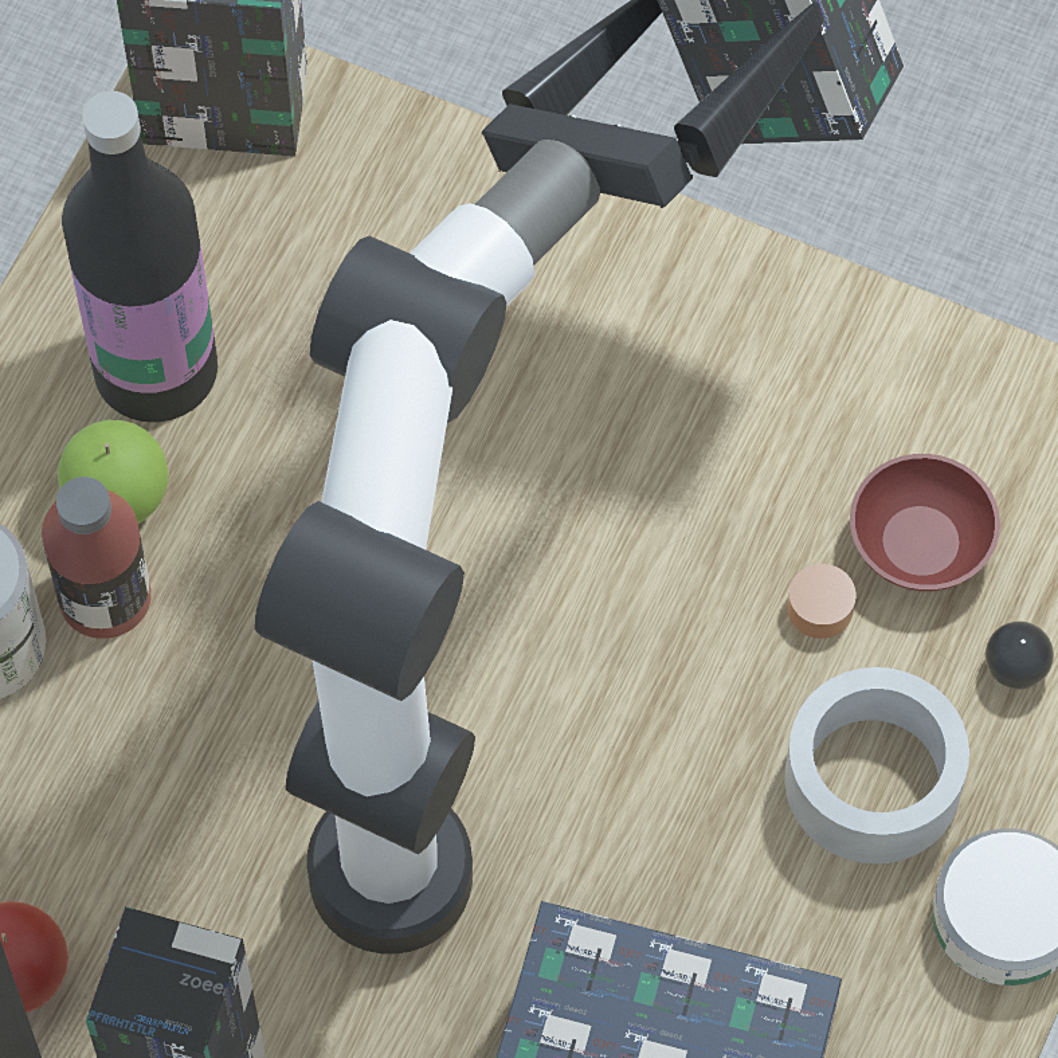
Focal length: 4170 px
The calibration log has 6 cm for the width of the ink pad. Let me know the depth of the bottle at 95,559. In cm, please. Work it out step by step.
Actual size ≈ 5.3 cm
Edges: (50, 568), (141, 545)
Size in pixels = √((141 − 50)² + (568 − 545)²) = 94 px
Depth = focal length × actual size ÷ size in pixels = 4170 × 5.3 ÷ 94 = 235.1 cm
